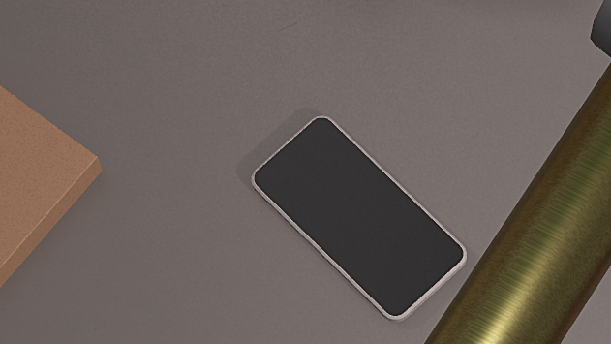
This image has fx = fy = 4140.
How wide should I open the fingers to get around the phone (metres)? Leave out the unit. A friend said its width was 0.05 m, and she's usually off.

0.07

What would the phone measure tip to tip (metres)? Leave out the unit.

0.15

